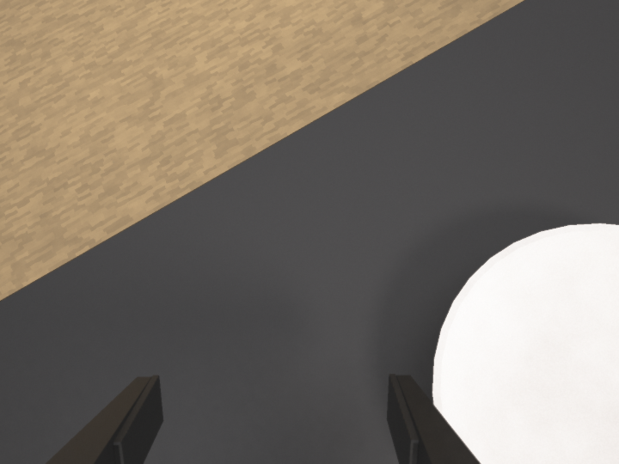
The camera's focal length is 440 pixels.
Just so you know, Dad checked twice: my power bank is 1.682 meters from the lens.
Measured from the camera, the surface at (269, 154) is 0.258 meters away.
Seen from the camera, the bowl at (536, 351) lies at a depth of 0.201 meters.
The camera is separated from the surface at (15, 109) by 1.317 meters.
